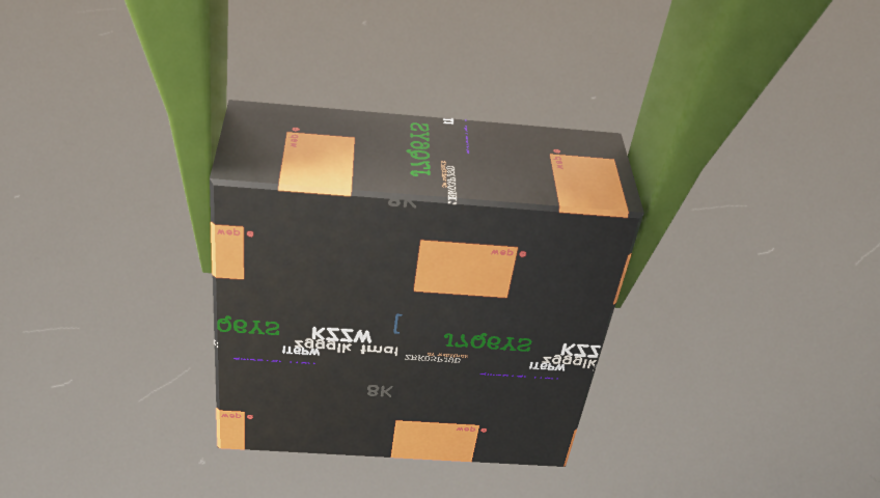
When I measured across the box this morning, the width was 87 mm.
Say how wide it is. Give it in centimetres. 8.7
